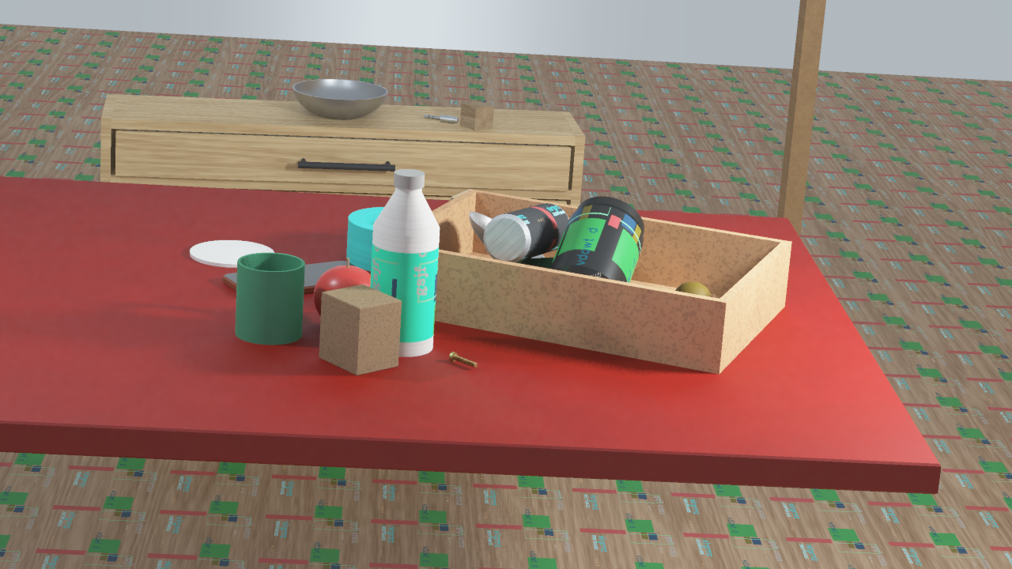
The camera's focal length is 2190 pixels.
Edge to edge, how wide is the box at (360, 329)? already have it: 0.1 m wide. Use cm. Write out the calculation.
Real span = 10.0 cm (given)
No estimate is needed, so the answer is 10.0 cm.
